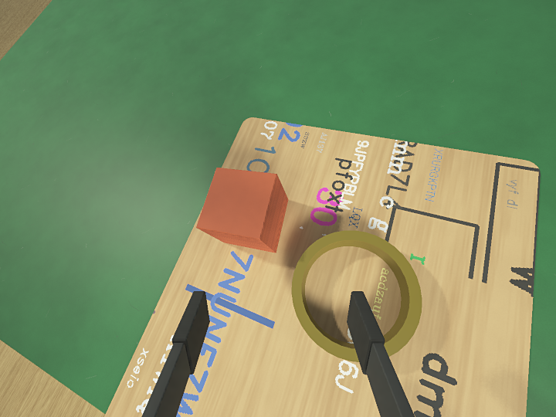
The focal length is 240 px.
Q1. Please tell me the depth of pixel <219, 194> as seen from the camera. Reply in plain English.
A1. Close to 19.8 cm.

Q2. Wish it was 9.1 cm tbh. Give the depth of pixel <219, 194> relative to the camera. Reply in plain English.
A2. The camera is 19.8 cm from pixel <219, 194>.

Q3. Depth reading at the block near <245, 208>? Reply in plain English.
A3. Its depth is about 18.8 cm.

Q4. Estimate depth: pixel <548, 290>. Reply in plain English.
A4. Roughly 17.6 cm.

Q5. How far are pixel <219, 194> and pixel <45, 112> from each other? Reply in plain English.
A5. Around 39.9 cm.

